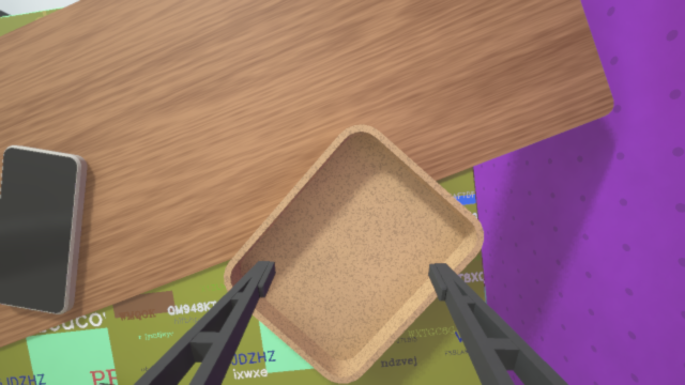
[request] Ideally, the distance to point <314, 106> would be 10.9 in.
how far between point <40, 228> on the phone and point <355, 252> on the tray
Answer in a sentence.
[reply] The vector from point <40, 228> on the phone to point <355, 252> on the tray has a length of 10.7 in.
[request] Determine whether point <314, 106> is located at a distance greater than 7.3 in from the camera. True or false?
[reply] true
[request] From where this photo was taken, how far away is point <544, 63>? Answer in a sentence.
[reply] Relative to the camera, point <544, 63> sits at a depth of 8.4 in.
